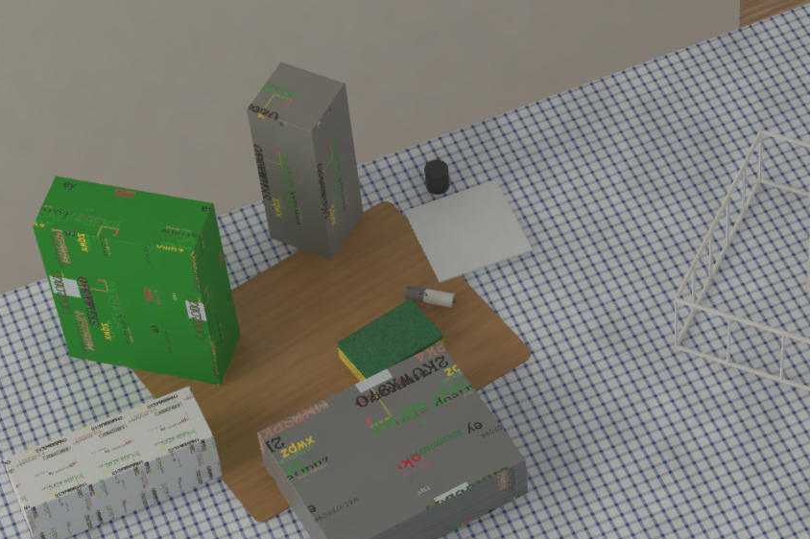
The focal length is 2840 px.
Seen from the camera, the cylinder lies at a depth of 2.9m.
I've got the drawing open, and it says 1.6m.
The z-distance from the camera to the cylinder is 1.6m.
